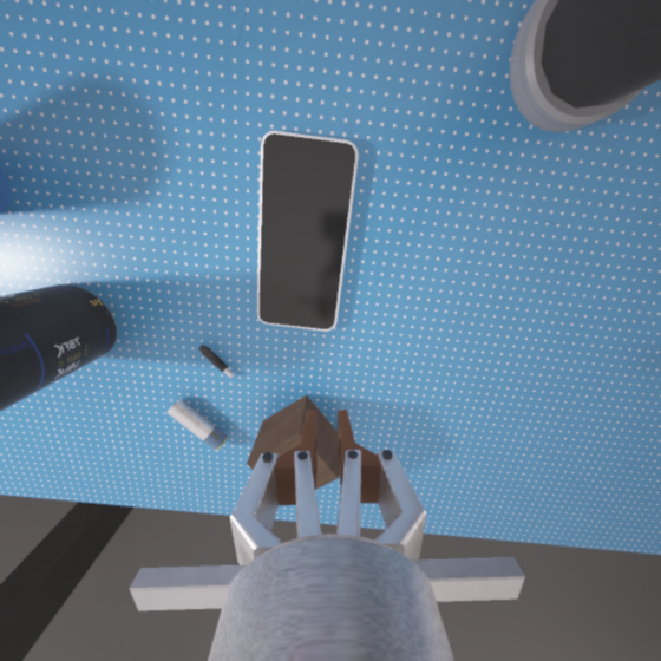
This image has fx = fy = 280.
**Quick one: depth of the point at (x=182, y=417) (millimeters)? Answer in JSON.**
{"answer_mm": 278}

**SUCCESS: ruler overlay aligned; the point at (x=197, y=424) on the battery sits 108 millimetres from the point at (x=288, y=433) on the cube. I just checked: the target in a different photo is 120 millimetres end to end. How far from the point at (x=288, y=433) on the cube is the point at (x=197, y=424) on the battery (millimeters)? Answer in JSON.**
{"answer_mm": 108}

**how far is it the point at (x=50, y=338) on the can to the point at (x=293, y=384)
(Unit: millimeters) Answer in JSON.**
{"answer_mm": 192}

